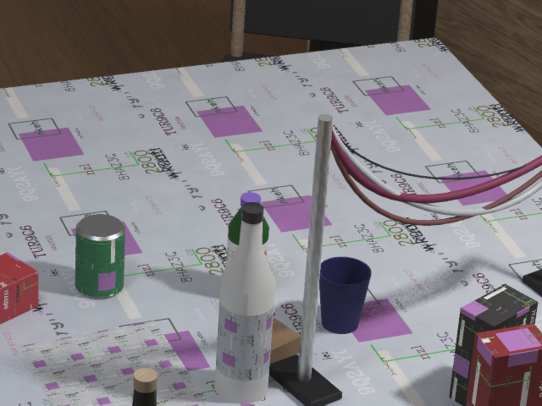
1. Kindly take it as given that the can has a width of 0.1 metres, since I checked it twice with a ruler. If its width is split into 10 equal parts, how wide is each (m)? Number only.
0.01
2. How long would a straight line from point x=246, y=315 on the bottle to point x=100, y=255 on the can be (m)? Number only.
0.46
